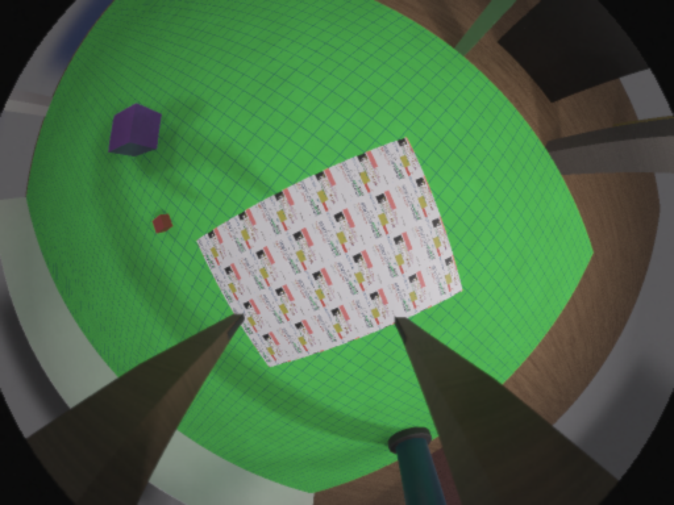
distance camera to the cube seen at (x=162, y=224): 239 mm
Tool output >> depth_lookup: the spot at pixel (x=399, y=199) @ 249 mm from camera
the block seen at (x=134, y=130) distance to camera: 182 mm
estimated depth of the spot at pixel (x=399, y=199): 249 mm
